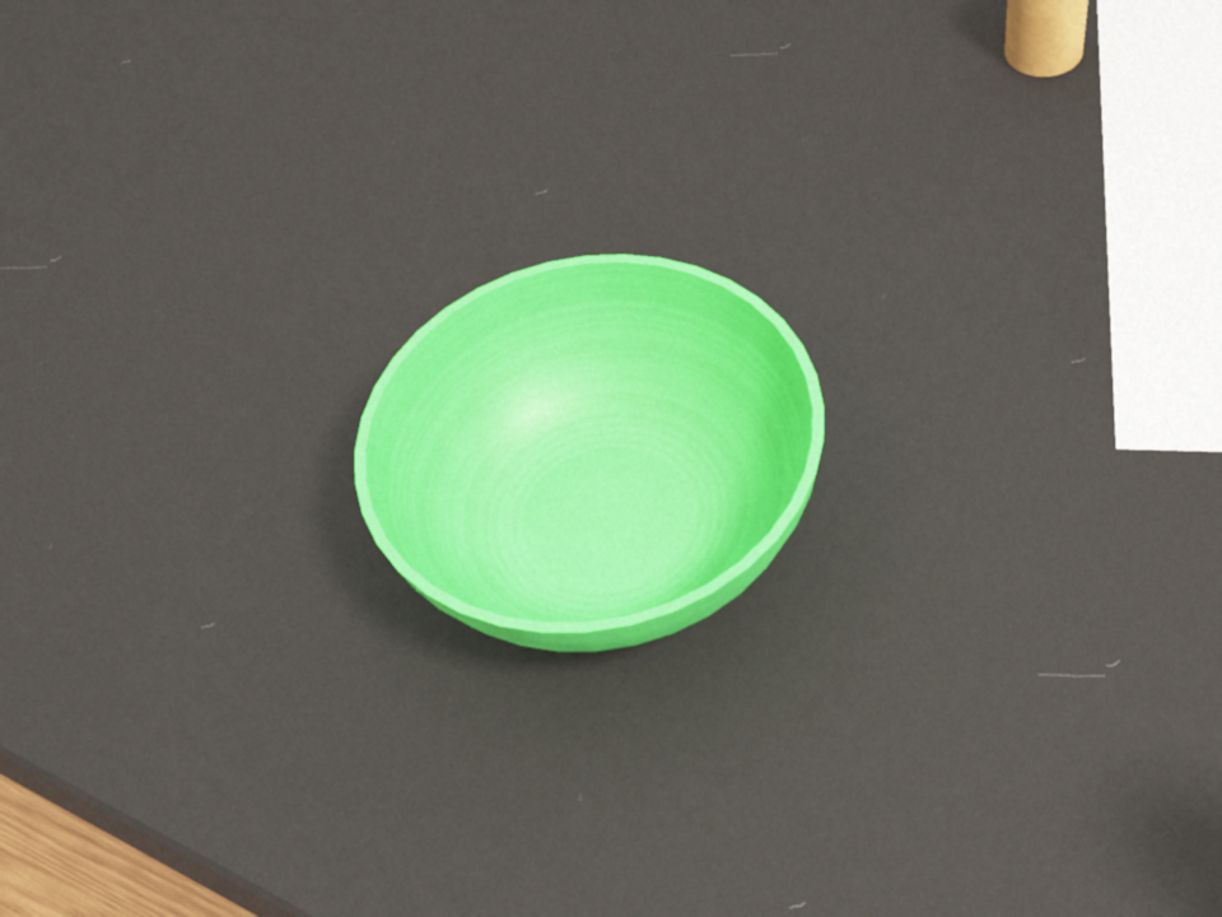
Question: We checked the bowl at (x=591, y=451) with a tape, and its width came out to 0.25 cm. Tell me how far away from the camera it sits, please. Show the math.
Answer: 0.25 cm can't be right, so I'll go by the picture.
True size ≈ 13.1 cm
Opposite edges: (355, 452), (819, 452)
Apparent size = 819 − 355 = 464 px
Focal length ≈ 1720 px
Depth = focal length × true size ÷ apparent size = 1720 × 13.1 ÷ 464 = 48.6 cm
